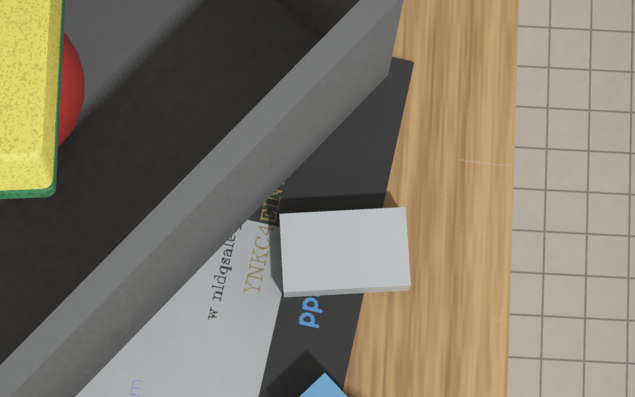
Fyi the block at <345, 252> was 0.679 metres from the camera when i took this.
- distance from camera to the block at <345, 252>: 0.679 metres
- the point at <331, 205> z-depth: 0.702 metres
